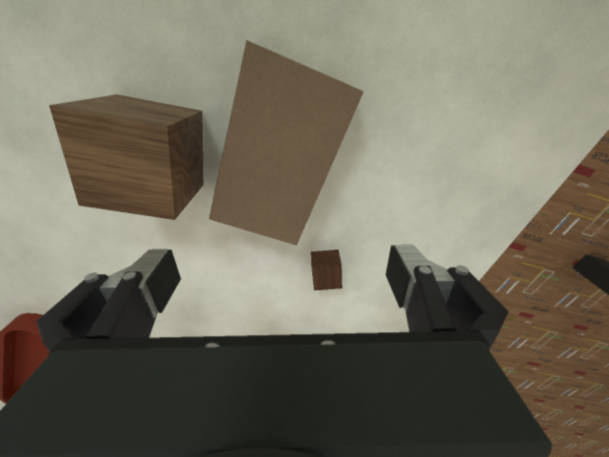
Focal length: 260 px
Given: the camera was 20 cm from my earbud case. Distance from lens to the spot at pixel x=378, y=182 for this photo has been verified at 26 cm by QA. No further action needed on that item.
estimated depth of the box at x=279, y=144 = 20 cm
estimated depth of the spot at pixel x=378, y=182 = 26 cm
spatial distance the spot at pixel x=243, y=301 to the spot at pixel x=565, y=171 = 38 cm
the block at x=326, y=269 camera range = 28 cm
